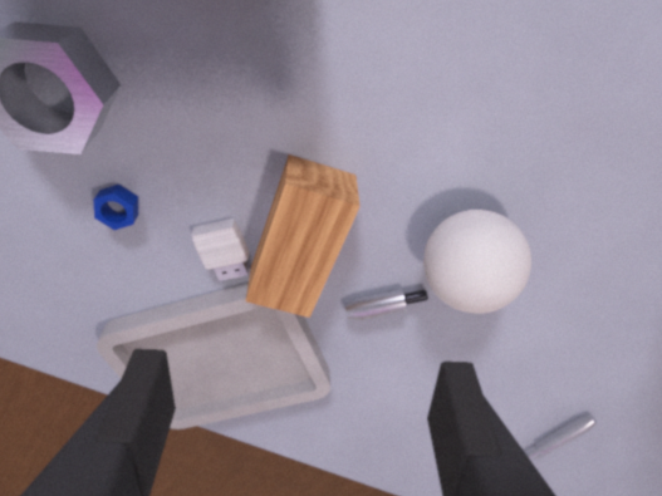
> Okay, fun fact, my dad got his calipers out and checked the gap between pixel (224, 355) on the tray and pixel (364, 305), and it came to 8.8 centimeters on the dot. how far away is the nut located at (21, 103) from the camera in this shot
~19.4 centimeters.
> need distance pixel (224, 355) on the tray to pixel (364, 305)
8.8 centimeters.
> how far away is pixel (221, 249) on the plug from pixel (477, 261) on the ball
~11.3 centimeters.
